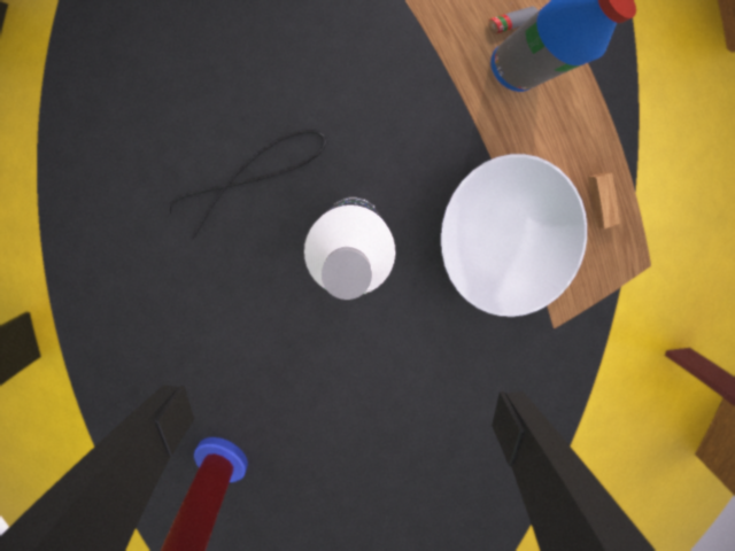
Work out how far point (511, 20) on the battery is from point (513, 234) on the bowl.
About 27.5cm, straight-line.
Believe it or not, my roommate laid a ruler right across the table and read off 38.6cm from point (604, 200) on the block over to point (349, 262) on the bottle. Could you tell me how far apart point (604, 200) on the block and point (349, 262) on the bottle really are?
That's given as 38.6cm.
